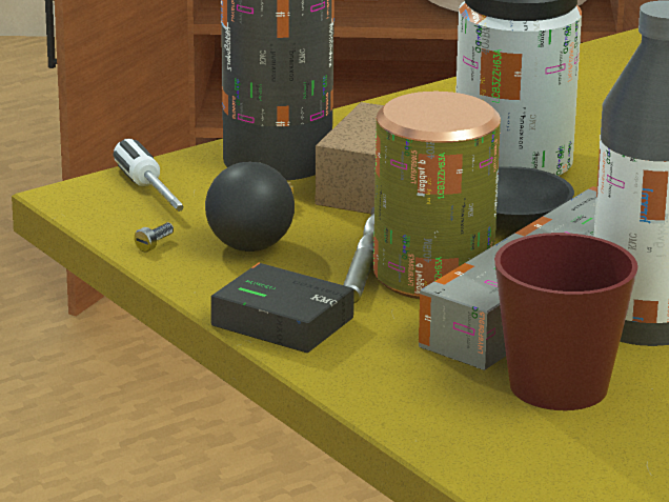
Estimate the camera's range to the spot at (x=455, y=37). About 3301 mm.
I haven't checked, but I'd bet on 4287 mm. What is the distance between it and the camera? About 3301 mm.
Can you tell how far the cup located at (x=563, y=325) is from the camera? About 1189 mm.
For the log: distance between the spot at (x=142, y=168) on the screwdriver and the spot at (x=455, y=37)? About 1865 mm.
